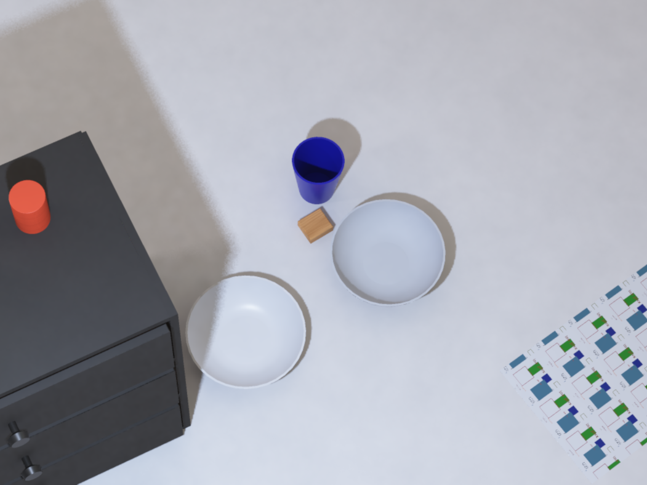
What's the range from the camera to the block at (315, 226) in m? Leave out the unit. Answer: 3
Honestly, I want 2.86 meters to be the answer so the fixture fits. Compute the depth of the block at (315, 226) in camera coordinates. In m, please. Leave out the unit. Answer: 3
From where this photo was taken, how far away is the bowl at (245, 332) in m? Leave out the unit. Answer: 2.95
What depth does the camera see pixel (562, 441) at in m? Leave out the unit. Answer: 2.9
